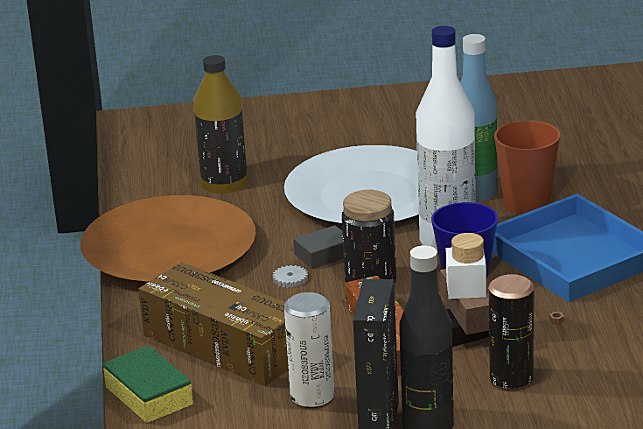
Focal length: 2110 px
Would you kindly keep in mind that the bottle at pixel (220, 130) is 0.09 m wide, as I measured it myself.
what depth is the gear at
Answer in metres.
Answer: 3.86
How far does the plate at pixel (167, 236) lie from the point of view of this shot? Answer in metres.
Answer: 4.03
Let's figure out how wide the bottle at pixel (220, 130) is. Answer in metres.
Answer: 0.09
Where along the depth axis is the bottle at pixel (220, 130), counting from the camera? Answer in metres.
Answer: 4.1
